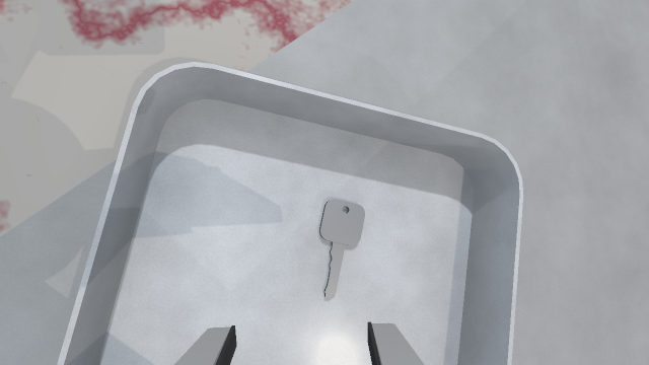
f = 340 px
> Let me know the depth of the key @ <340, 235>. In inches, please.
7.3 inches
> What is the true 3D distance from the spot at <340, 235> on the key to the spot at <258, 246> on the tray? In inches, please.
1.7 inches
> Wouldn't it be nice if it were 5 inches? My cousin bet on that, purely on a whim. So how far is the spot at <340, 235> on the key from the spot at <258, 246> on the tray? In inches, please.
1.7 inches
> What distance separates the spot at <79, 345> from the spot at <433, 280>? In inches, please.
6.7 inches
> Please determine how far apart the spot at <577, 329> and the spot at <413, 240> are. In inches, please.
4.9 inches
